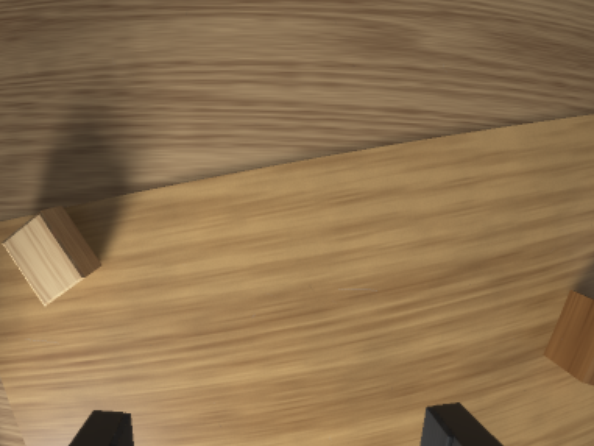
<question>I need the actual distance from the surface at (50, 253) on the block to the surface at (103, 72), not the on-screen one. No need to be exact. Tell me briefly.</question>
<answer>My estimate is 0.09 m.</answer>
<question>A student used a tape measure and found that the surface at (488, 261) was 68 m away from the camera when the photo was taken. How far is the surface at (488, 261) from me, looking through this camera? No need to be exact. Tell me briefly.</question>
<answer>That 68 m doesn't fit this picture. I'd estimate 0.25 m.</answer>
